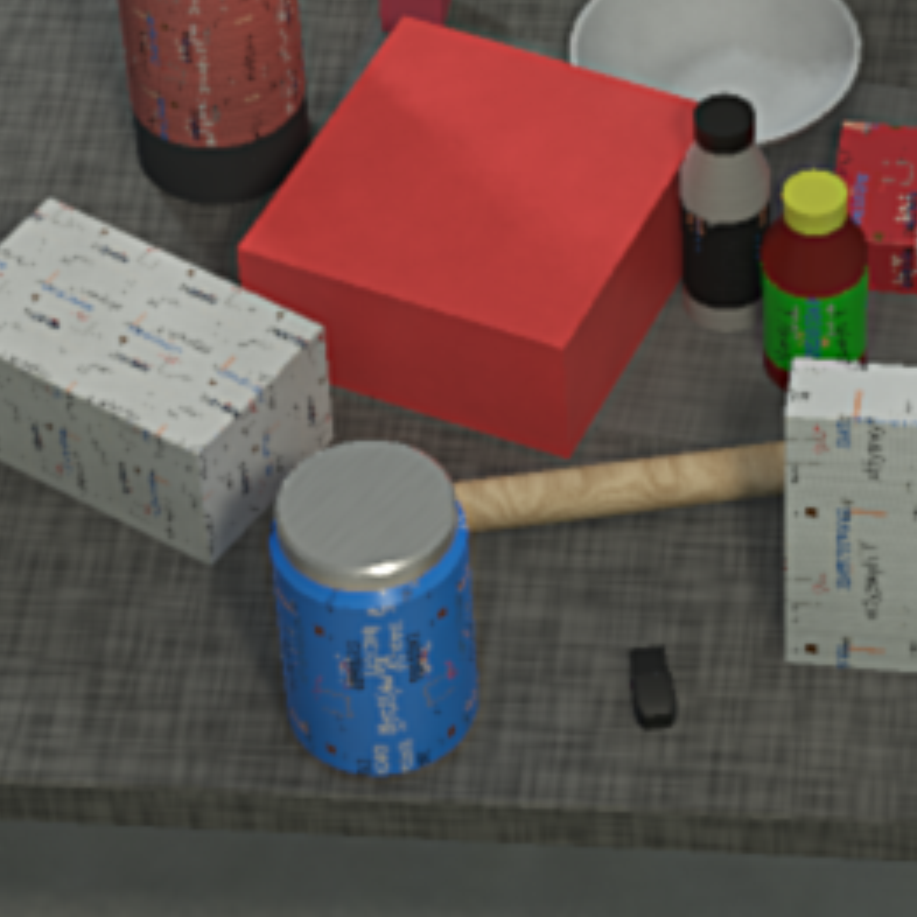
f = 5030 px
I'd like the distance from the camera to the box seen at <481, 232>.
2.4 m

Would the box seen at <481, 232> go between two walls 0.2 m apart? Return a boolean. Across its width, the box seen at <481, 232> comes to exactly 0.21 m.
false

